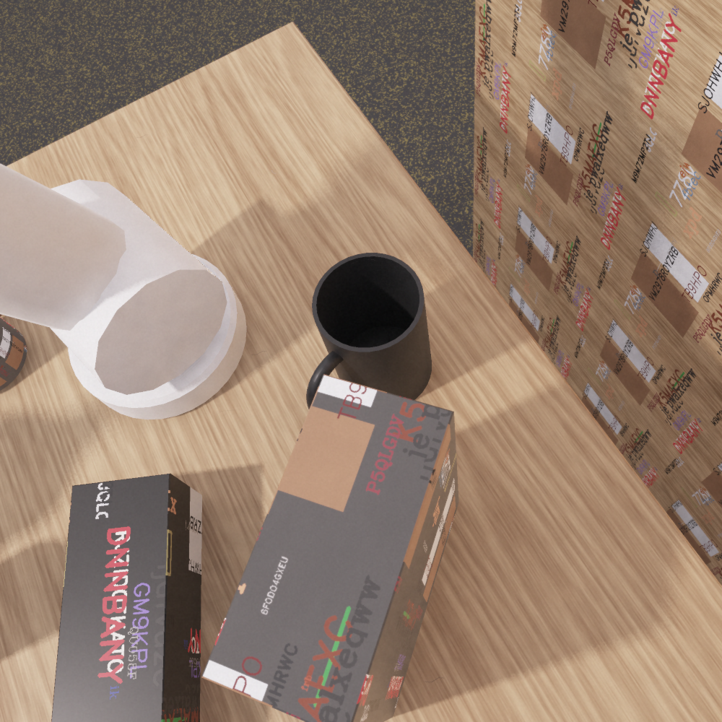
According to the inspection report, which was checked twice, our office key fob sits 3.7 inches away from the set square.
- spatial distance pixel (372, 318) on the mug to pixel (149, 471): 8.4 inches
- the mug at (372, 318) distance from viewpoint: 21.9 inches
